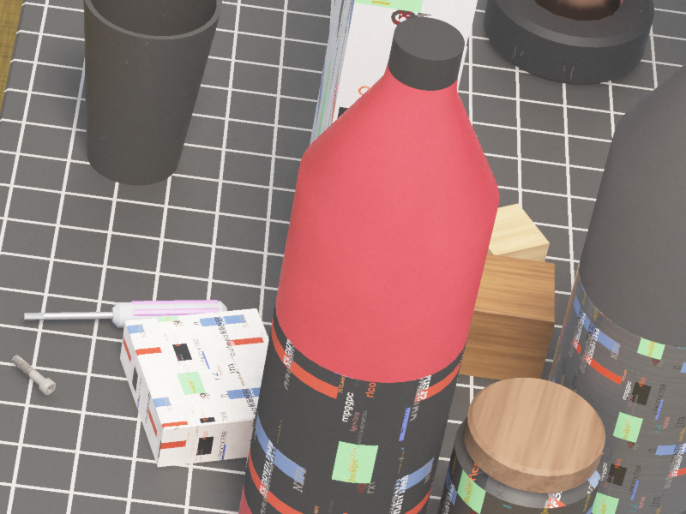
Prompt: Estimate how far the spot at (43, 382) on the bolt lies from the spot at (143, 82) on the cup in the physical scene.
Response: Approximately 0.18 m

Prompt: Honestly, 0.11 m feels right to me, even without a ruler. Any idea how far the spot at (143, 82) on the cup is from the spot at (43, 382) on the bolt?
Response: Approximately 0.18 m

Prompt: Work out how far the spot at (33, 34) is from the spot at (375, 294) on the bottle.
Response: Approximately 0.51 m

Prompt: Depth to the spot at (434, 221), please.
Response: Approximately 1.2 m

